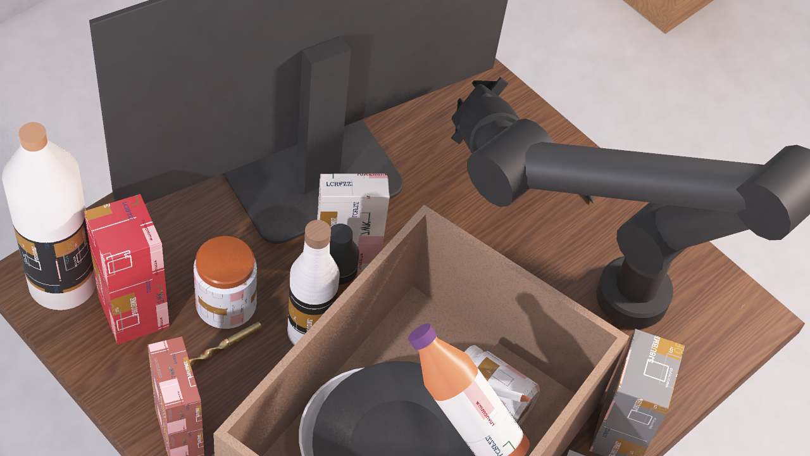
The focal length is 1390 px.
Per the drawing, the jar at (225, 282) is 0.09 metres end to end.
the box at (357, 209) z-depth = 1.26 metres
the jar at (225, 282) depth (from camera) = 1.24 metres
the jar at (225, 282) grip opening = 0.06 metres
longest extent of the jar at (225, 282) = 0.09 metres
